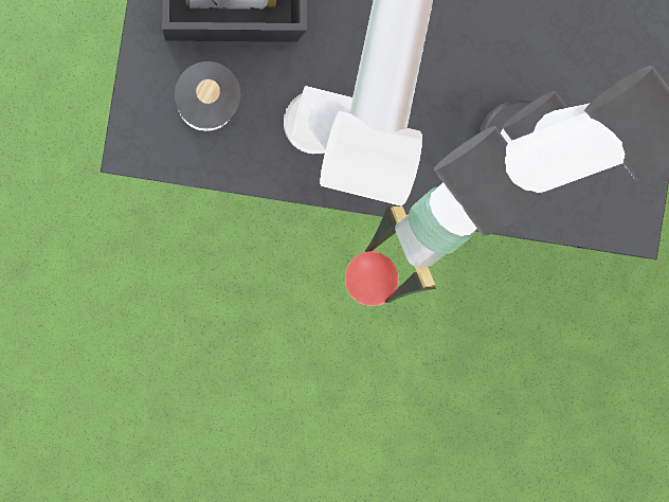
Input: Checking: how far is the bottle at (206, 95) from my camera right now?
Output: about 155 cm
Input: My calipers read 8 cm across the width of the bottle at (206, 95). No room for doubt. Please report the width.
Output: 8 cm
